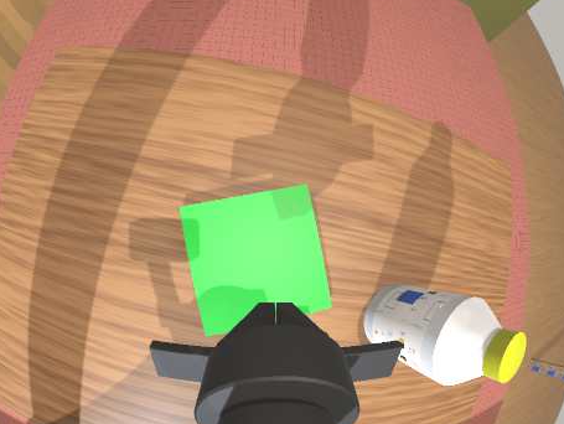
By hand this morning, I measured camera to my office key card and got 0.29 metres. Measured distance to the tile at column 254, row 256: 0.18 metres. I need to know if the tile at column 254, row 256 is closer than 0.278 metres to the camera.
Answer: Yes.
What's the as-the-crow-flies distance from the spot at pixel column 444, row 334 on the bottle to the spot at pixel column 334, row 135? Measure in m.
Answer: 0.163 metres.
